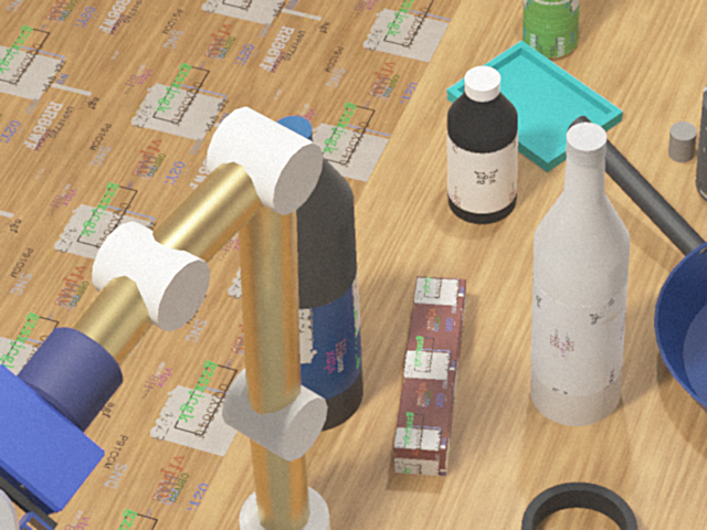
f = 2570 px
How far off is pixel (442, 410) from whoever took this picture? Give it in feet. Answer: 6.9
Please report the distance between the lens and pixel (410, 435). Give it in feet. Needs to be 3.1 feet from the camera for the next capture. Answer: 6.9
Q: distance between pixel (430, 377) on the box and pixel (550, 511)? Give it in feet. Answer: 0.5
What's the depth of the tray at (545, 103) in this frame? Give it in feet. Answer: 7.9
